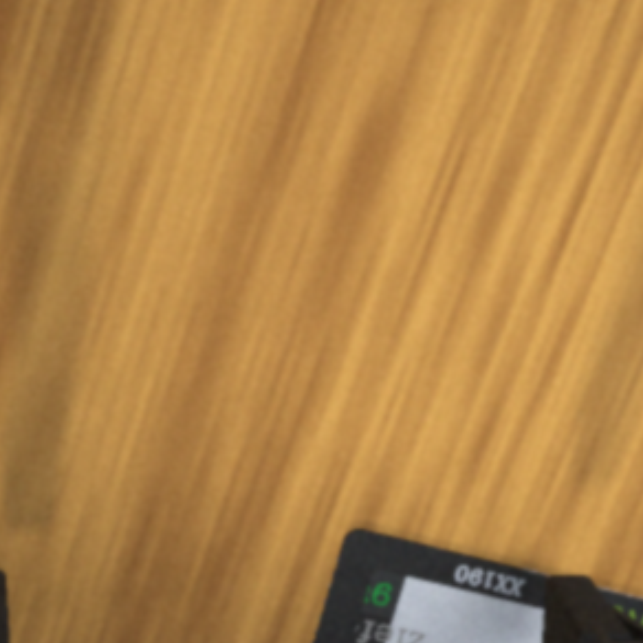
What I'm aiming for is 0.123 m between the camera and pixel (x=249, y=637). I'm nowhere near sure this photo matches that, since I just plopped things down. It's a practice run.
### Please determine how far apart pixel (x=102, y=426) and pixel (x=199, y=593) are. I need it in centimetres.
3.7cm

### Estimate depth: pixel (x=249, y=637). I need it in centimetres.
16.2cm

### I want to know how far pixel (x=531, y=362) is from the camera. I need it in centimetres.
15.6cm

